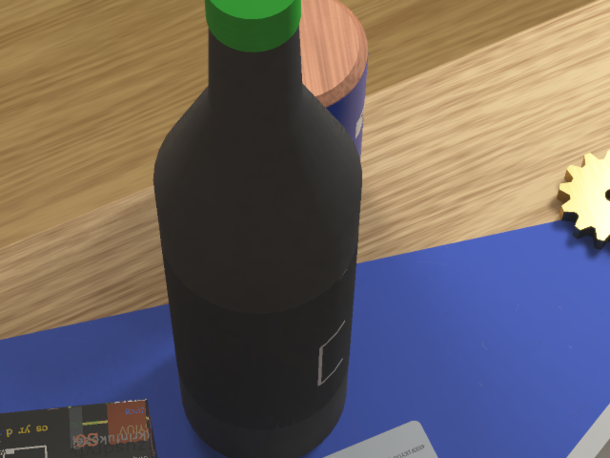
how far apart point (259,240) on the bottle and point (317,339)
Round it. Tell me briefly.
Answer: About 9 centimetres.
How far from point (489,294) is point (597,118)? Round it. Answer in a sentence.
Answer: The distance is about 12 centimetres.
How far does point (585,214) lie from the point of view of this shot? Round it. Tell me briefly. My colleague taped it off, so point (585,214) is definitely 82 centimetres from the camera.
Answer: 82 centimetres from the camera.
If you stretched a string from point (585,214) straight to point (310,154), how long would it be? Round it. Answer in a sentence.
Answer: I get 27 centimetres.
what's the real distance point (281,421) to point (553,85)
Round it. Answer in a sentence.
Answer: I get 25 centimetres.
